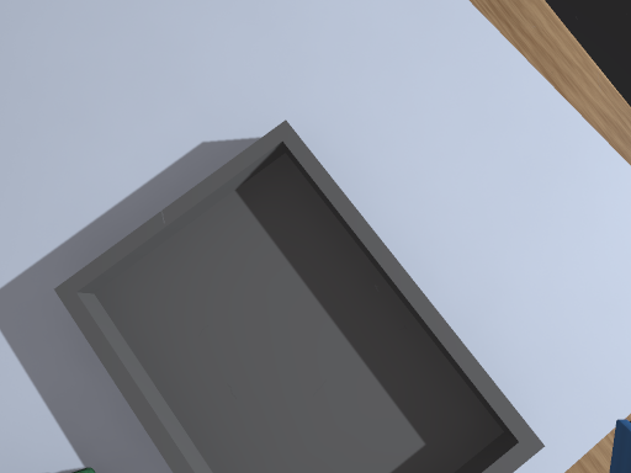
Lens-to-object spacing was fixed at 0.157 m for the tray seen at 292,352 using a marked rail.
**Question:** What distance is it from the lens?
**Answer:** Depth: 0.157 m.

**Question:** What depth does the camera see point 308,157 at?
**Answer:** It's 0.153 m away.

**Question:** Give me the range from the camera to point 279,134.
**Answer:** 0.154 m.

